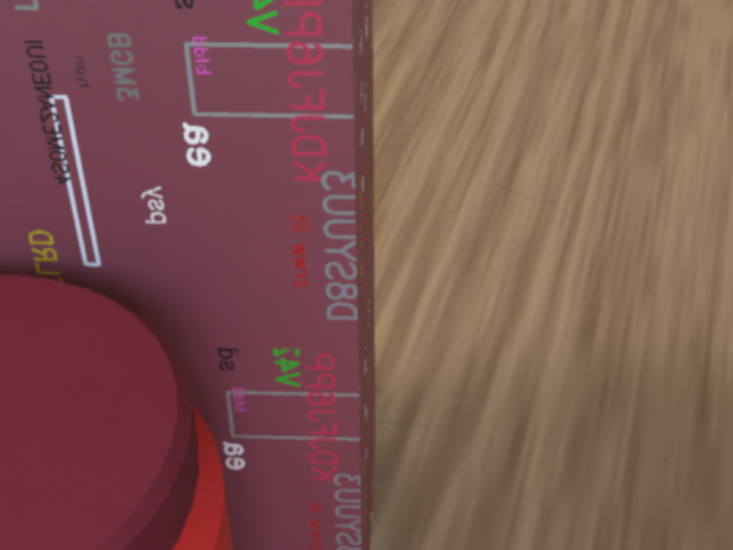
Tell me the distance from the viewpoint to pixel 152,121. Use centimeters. 19 centimetres
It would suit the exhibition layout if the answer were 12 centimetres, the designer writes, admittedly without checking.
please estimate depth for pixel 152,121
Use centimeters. 19 centimetres
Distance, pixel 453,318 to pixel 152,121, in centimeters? 22 centimetres
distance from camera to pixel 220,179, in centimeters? 20 centimetres
